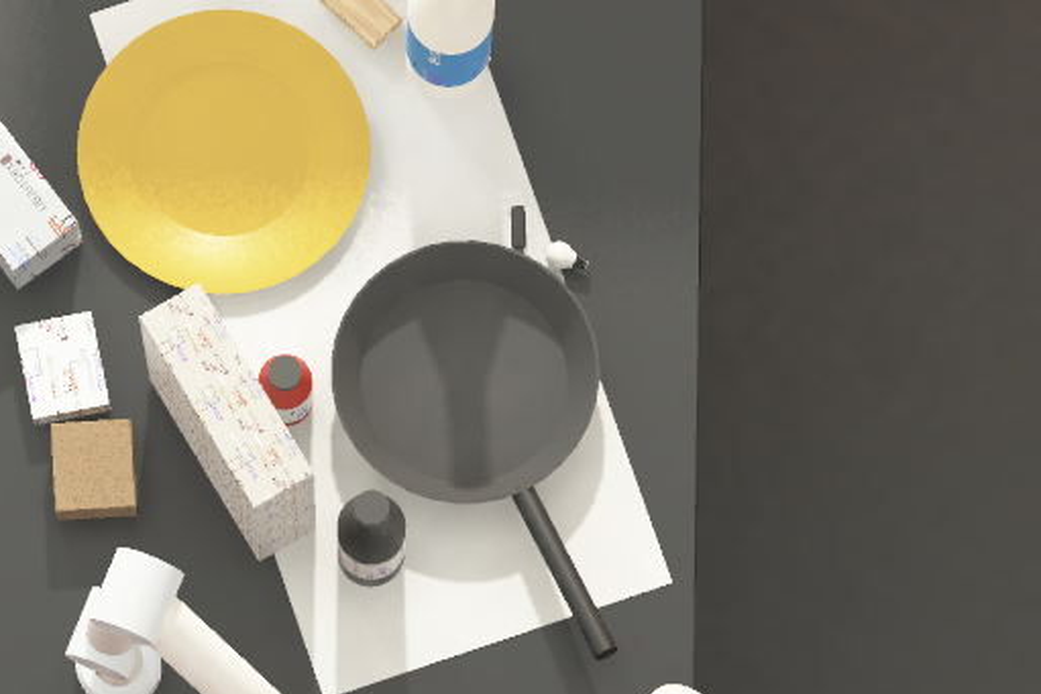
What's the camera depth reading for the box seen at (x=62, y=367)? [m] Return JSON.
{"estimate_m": 4.68}
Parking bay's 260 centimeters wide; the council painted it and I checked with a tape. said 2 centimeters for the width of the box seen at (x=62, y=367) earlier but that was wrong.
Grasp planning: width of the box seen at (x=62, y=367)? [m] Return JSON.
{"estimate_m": 0.07}
